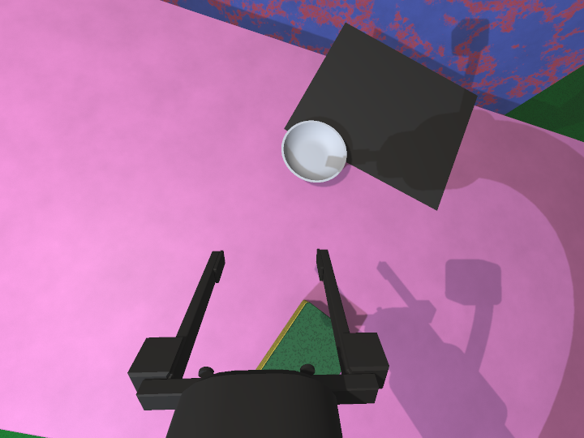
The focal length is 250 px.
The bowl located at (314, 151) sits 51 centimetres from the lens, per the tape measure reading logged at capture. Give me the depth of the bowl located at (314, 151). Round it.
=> 51 centimetres.
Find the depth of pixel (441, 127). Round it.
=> Approximately 57 centimetres.
